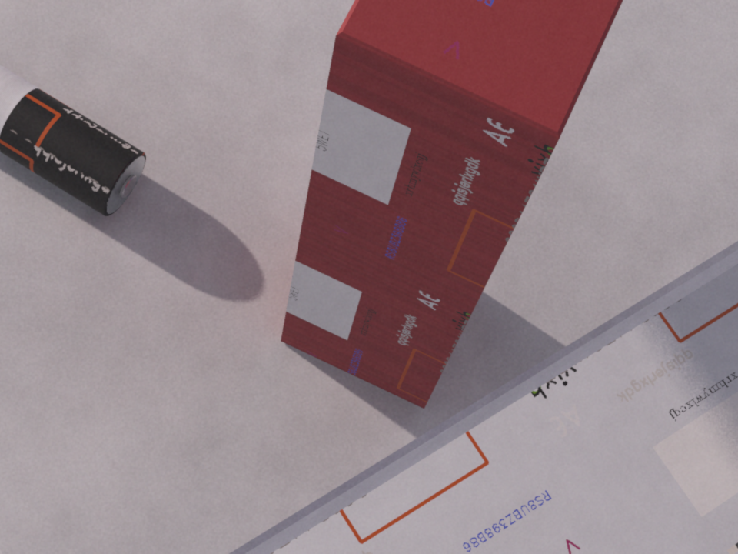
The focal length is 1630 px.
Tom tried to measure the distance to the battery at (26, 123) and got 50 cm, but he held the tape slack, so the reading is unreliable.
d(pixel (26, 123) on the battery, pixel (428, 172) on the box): 17 cm.
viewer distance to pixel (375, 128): 32 cm.
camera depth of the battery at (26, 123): 45 cm.
